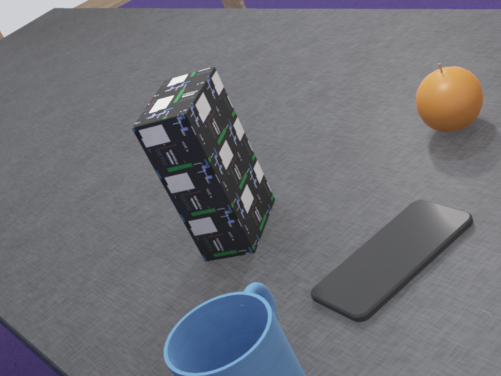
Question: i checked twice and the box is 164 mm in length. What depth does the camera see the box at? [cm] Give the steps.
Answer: Real size = 16.4 cm (your figure)
Endpoints: (165, 80), (245, 254)
Size in the image = √((245 - 165)² + (254 - 80)²) = 192 px
Focal length ≈ 770 px
Depth = focal length × real size / size in the image = 770 × 16.4 / 192 = 65.8 cm
